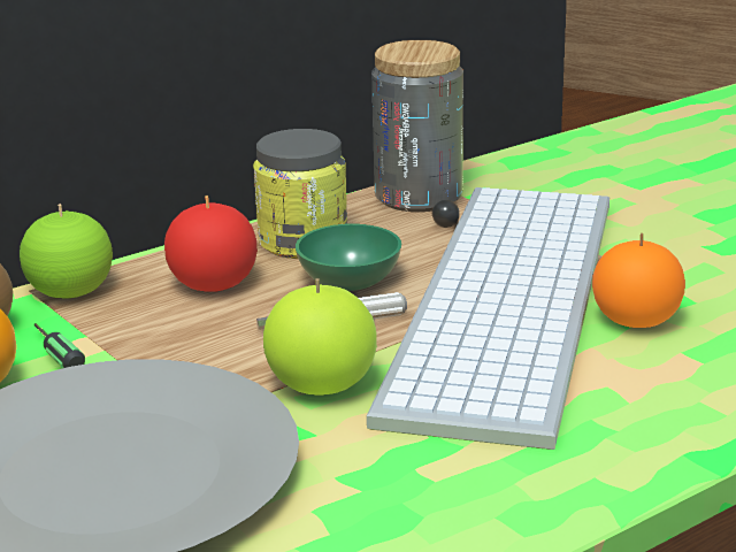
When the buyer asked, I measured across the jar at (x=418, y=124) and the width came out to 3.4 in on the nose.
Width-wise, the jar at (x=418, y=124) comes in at 3.4 in.
